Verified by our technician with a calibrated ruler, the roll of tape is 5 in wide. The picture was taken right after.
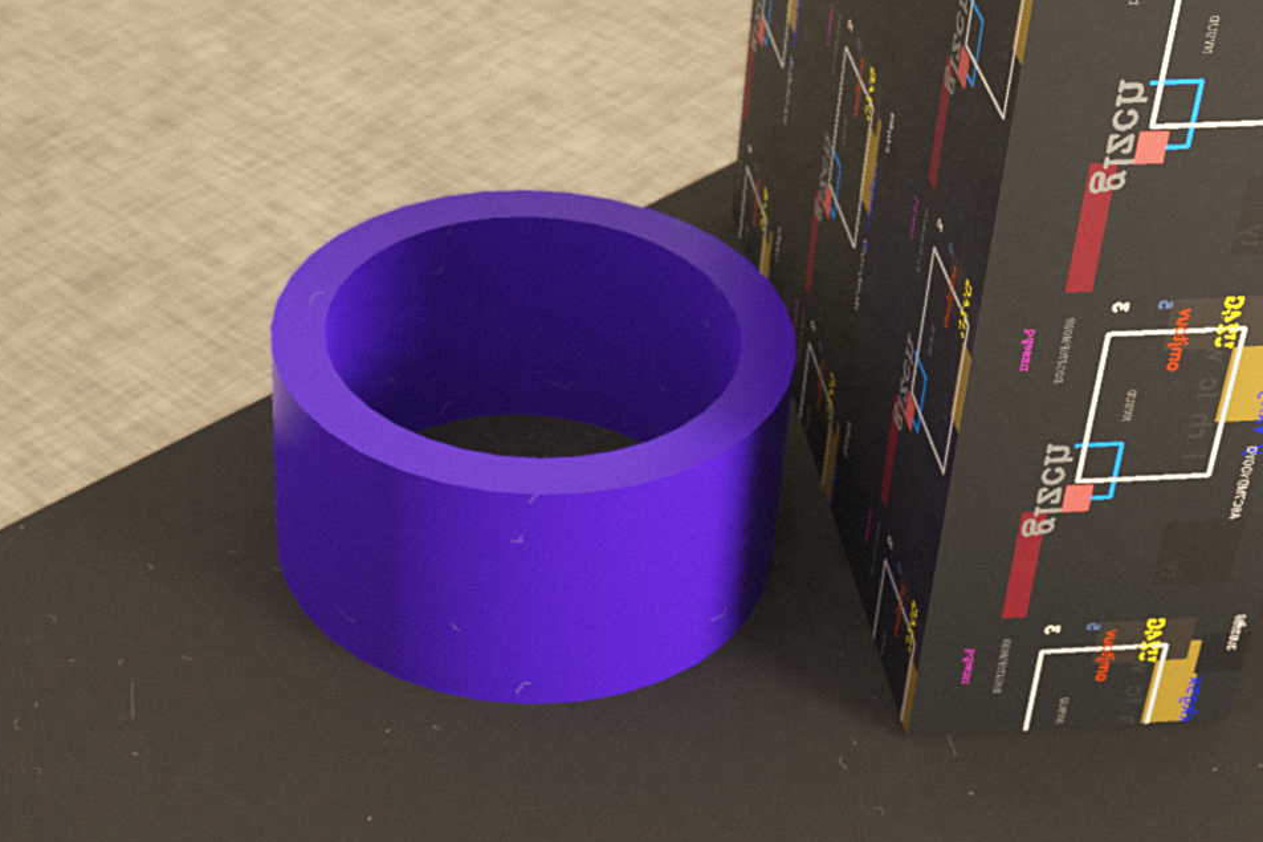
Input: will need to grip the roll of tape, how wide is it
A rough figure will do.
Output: The stated value is 5 in.
